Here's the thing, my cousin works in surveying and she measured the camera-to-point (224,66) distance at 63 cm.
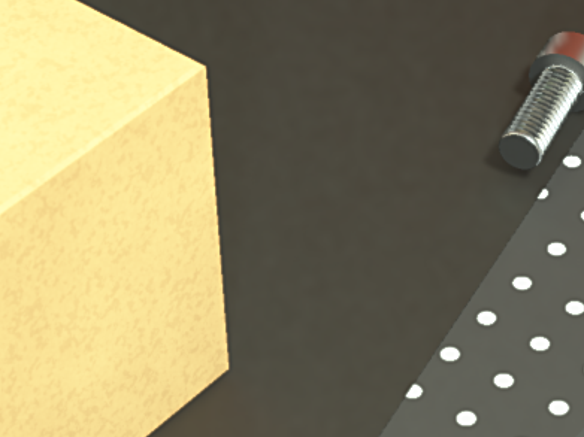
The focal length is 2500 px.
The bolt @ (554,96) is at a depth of 60 cm.
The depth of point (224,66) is 63 cm.
